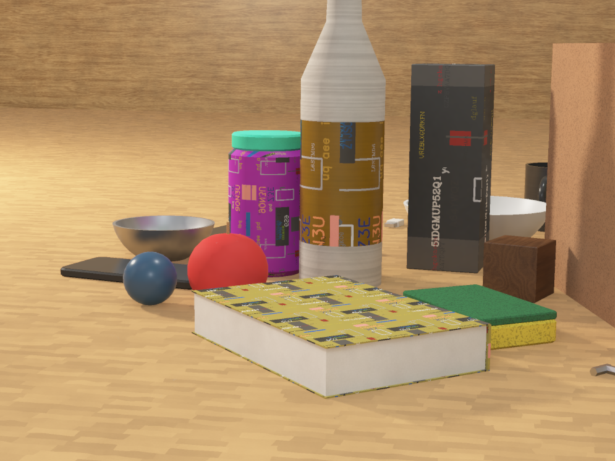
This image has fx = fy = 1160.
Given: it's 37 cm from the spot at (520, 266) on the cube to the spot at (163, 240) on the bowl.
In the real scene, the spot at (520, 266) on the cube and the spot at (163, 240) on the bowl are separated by 37 cm, point to point.
